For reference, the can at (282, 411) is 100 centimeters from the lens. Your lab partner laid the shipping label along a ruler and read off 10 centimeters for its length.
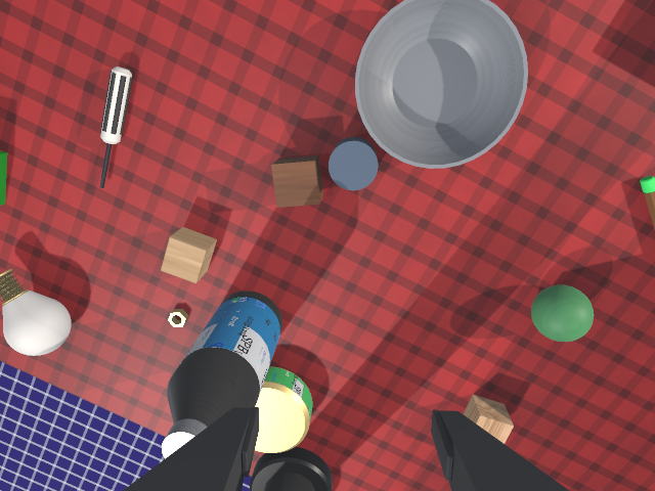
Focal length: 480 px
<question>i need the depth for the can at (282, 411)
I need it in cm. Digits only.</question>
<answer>100</answer>
